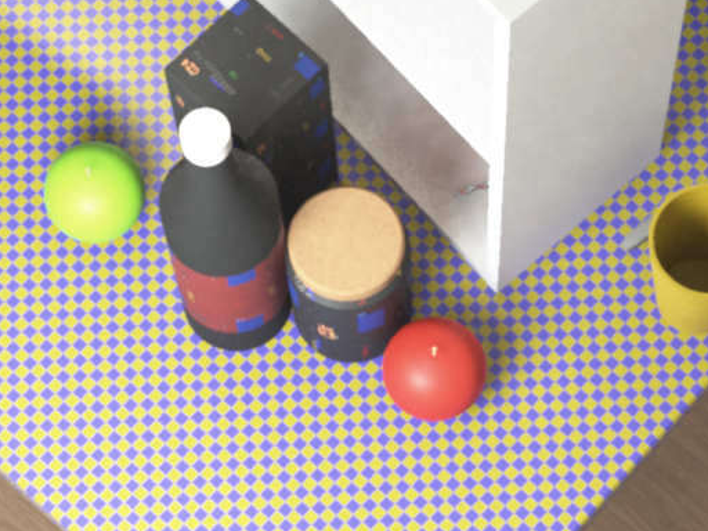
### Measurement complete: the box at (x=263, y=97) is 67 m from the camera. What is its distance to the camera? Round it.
That 67 m doesn't fit this picture. I'd estimate 1.9 m.

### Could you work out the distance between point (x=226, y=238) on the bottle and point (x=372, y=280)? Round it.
0.1 m

